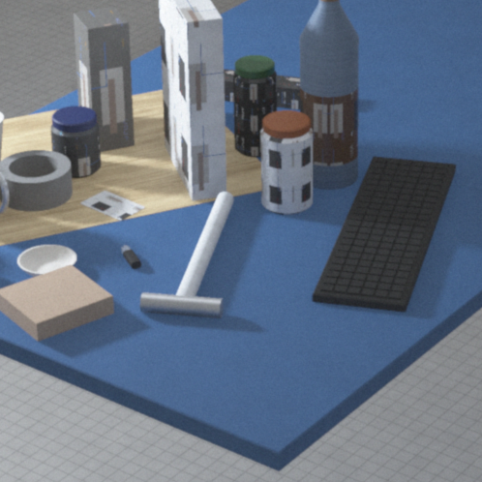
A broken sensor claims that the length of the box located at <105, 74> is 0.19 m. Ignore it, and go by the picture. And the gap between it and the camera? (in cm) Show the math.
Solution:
True span ~ 22.6 cm
Edges: (100, 8), (108, 150)
Span in the image = sqrt((108 - 100)**2 + (150 - 8)**2) = 142 px
Focal length ~ 2060 px
Depth = focal length * true span / span in the image = 2060 * 22.6 / 142 = 327.9 cm
